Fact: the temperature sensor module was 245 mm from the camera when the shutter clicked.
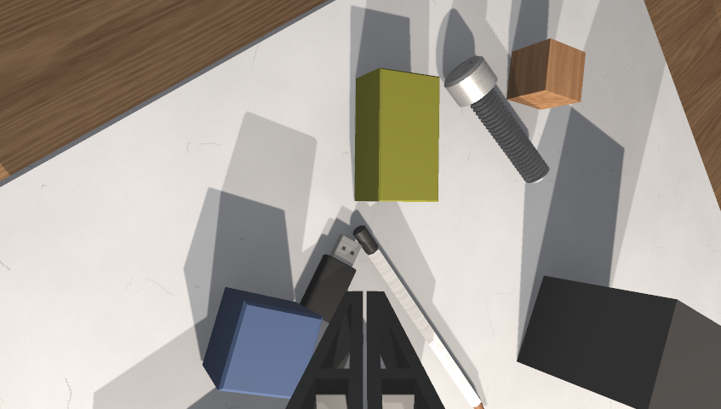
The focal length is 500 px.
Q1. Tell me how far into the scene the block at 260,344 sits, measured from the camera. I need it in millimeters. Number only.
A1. 194

